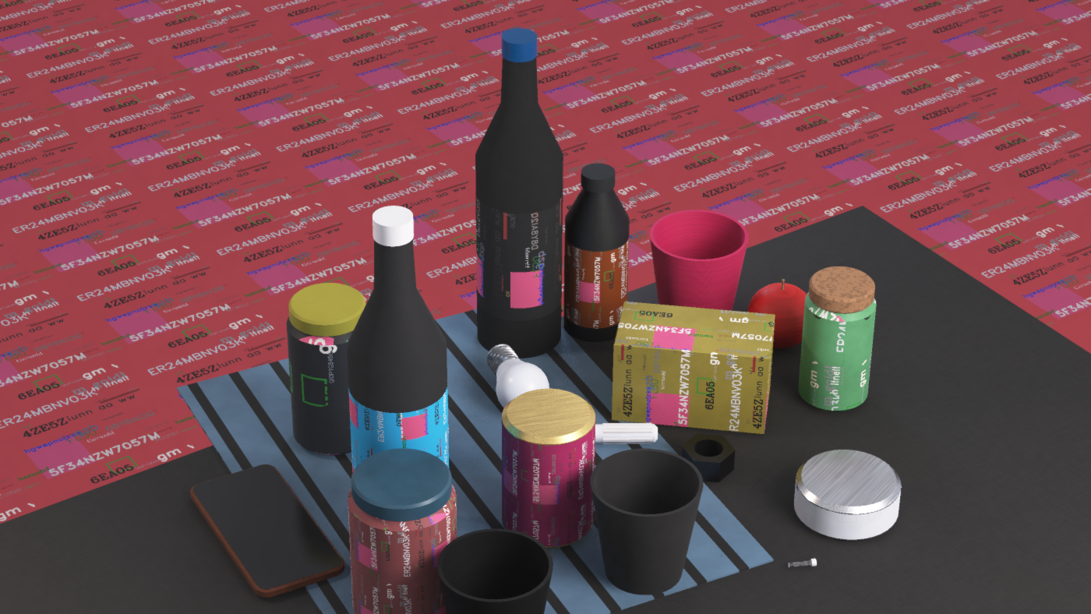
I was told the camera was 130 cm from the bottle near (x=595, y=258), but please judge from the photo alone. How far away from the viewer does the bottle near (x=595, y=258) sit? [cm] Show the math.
Physical span ≈ 16.8 cm
Opposite edges: (594, 341), (598, 163)
Apparent span = √((598 − 594)² + (341 − 163)²) = 178 px
Focal length ≈ 2440 px
Distance = focal length × physical span ÷ apparent span = 2440 × 16.8 ÷ 178 = 230.3 cm
